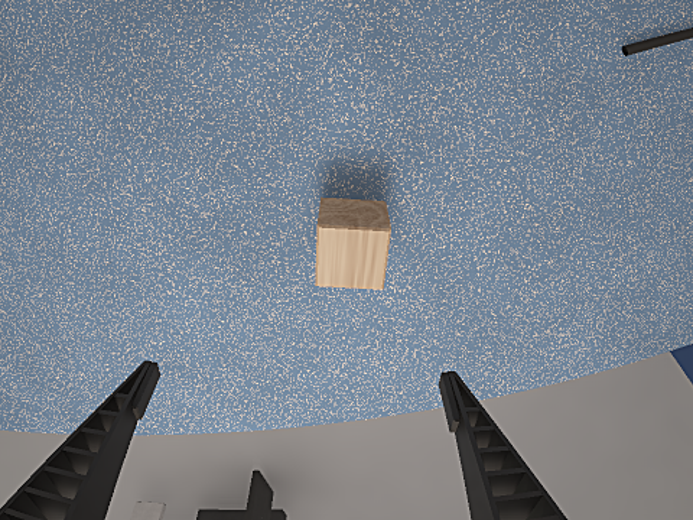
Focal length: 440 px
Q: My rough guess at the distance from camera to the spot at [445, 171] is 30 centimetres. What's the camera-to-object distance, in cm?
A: ~26.3 cm.
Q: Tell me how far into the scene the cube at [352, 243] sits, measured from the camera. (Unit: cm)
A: ~24.3 cm.
